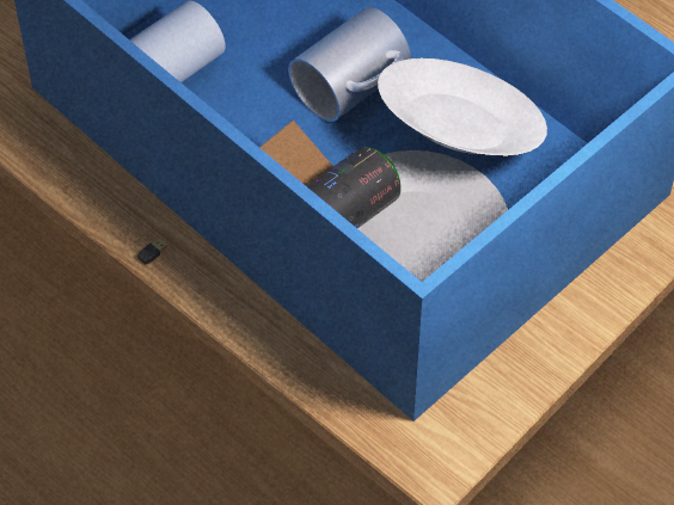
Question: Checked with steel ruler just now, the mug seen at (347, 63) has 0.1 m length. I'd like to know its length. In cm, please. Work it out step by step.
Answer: Physical size ≈ 10.0 cm (from the question)
So the length is 10.0 cm.
